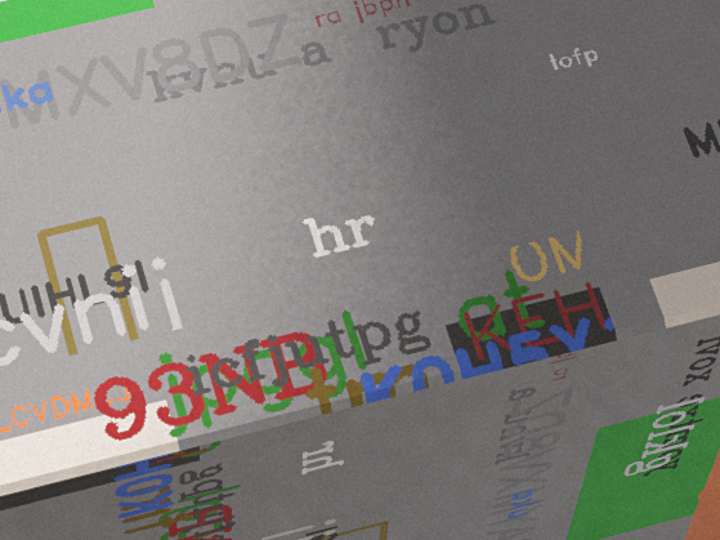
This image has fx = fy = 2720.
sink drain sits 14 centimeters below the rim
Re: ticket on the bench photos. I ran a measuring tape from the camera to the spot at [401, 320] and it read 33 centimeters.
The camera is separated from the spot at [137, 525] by 33.9 centimeters.
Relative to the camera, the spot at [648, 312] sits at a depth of 33.2 centimeters.
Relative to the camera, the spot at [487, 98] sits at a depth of 34.5 centimeters.
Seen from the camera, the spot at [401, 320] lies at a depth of 33 centimeters.
